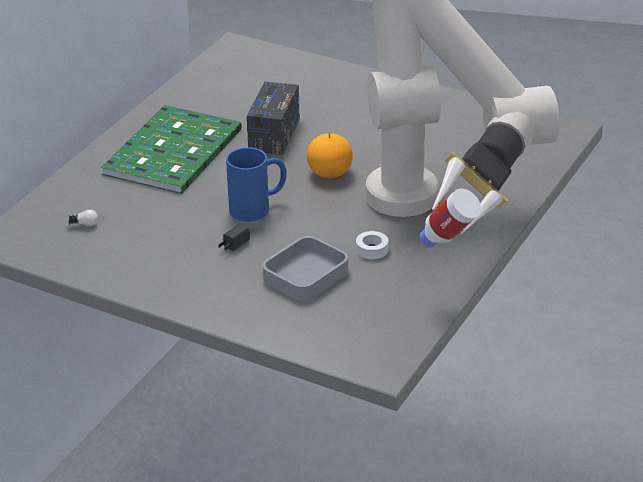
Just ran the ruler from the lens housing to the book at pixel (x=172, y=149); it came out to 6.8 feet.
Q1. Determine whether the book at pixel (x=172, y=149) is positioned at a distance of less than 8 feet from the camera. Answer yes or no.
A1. yes

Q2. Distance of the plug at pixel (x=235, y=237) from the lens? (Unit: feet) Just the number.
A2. 6.2

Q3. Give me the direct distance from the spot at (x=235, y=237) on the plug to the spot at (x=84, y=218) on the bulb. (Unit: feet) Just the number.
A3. 0.6

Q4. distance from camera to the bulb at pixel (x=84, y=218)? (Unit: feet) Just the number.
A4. 6.4

